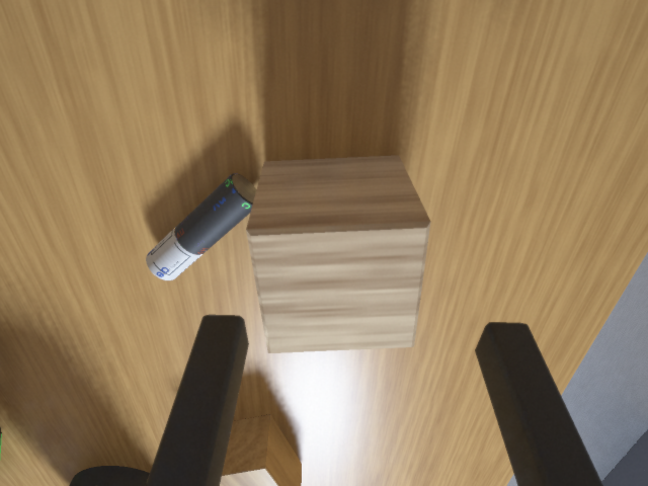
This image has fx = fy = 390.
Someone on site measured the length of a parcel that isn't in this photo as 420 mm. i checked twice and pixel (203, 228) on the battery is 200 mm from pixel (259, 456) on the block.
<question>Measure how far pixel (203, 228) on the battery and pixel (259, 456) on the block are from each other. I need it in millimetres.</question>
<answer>The stated value is 200 mm.</answer>
